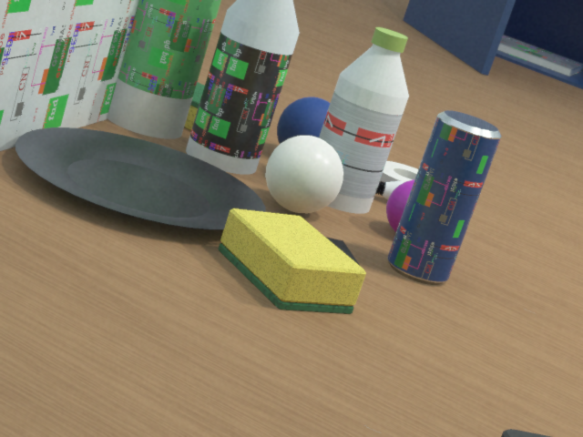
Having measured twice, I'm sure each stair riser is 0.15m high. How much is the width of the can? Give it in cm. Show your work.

Distance ≈ 102.3 cm
Endpoints: (412, 187), (474, 209)
Size in pixels = √((474 - 412)² + (209 - 187)²) = 66 px
Focal length ≈ 1290 px
Actual size = distance × size in pixels / focal length = 102.3 × 66 / 1290 = 5.2 cm
